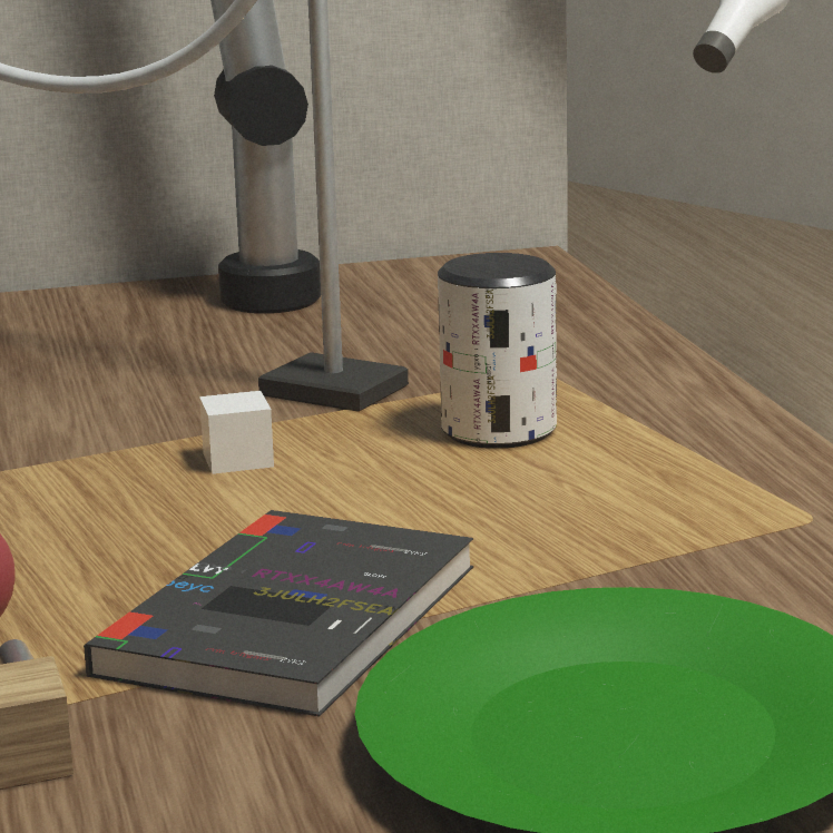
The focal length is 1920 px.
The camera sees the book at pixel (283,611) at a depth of 37 inches.
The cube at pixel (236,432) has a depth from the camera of 46 inches.
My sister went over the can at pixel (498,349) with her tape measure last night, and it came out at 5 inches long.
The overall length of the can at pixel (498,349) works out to 5 inches.
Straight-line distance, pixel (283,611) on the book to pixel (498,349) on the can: 12 inches.
